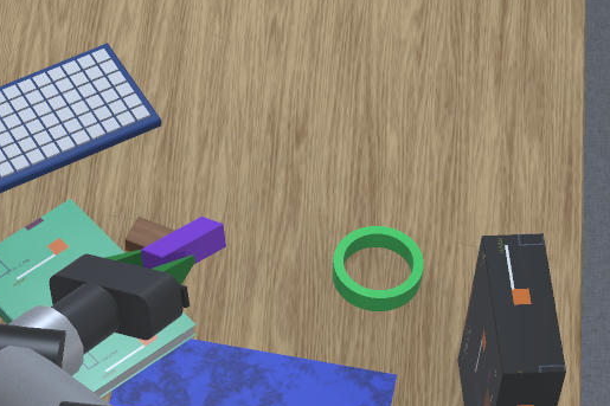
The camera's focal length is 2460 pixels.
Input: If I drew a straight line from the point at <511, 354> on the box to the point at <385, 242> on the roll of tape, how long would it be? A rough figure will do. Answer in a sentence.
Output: I'd say 0.4 meters.
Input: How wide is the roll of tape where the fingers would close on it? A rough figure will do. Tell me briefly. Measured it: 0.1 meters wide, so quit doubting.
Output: 0.1 meters
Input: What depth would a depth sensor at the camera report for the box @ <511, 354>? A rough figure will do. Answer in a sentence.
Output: The camera is 2.5 meters from the box @ <511, 354>.
